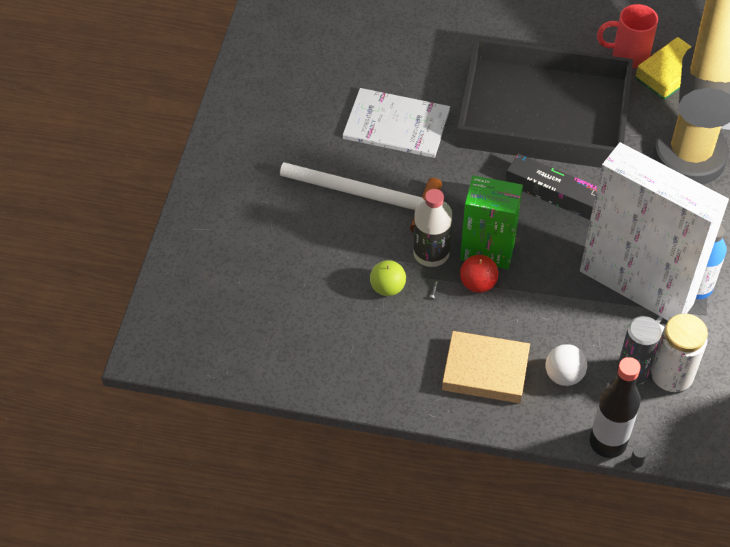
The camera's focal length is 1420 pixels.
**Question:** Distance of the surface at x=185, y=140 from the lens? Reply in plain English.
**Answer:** Looks like 11.5 feet.

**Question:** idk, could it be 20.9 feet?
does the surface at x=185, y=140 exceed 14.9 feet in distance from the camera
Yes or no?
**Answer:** No.

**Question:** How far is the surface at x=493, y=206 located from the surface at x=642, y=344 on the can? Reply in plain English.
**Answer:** 1.1 feet

